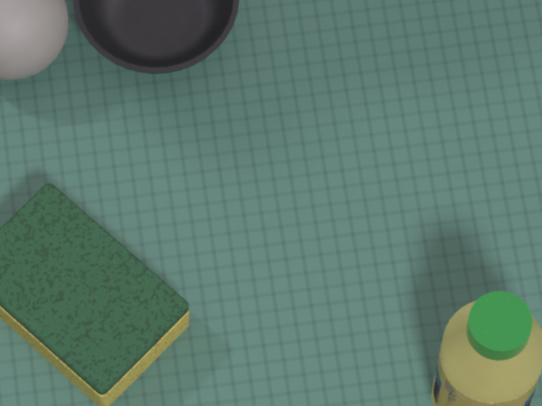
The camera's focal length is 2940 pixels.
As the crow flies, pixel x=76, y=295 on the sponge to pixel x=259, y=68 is 0.6 feet.
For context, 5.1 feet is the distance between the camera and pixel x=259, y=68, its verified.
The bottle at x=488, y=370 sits 4.6 feet from the camera.
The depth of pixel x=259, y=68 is 5.1 feet.
